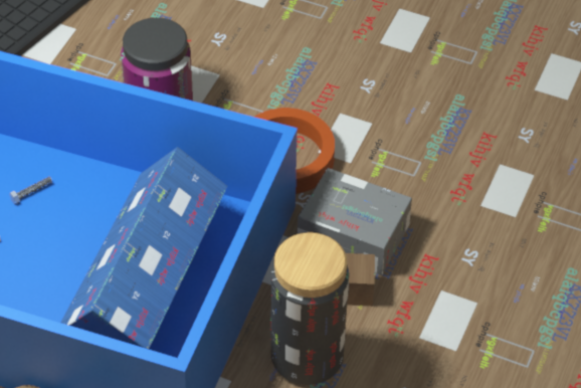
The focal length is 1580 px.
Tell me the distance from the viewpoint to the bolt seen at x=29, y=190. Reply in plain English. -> The range from the camera to the bolt seen at x=29, y=190 is 5.3 ft.
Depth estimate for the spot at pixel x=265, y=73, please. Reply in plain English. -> The spot at pixel x=265, y=73 has a depth from the camera of 5.7 ft.
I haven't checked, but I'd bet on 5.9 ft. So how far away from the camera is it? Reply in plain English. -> Along the camera's viewing axis, the spot at pixel x=265, y=73 is 5.7 ft out.
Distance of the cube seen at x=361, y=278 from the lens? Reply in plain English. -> In camera coordinates, the cube seen at x=361, y=278 has a depth of 5 ft.
